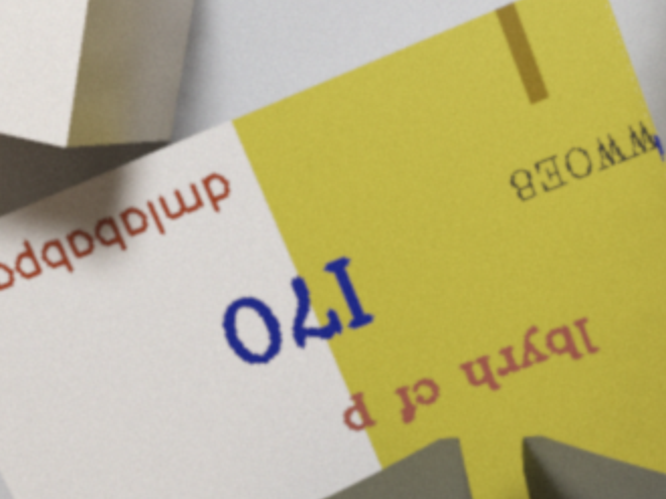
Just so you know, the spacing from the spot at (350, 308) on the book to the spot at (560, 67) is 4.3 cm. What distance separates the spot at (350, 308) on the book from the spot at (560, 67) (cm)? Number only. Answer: 4.3
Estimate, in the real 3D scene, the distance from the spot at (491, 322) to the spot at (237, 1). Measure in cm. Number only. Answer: 6.2
